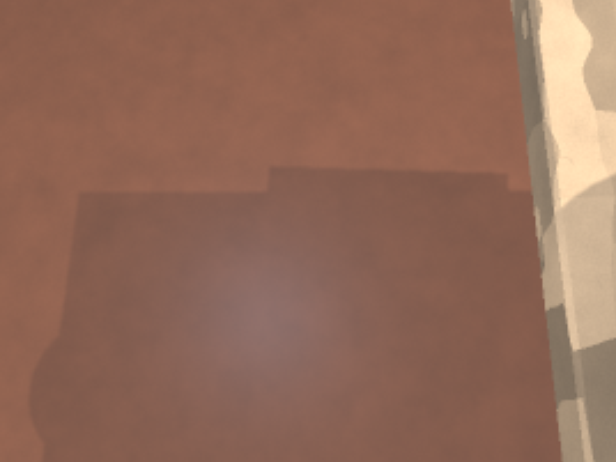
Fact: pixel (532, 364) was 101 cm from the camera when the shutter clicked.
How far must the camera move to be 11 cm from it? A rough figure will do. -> 90 cm
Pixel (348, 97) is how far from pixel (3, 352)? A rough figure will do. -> 59 cm
